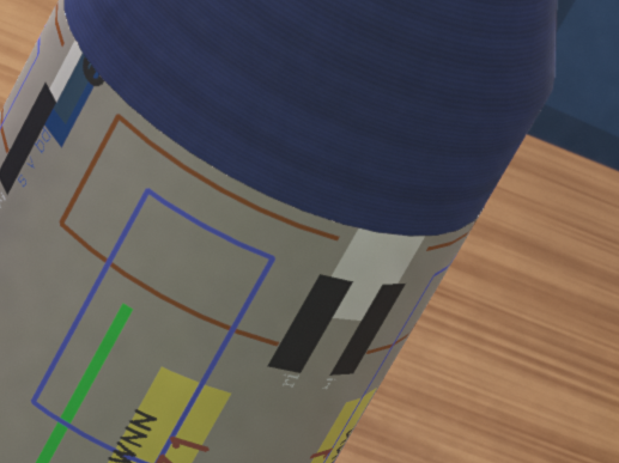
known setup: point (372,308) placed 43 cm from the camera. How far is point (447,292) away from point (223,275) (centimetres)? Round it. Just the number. 23
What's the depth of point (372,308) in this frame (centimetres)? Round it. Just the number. 43
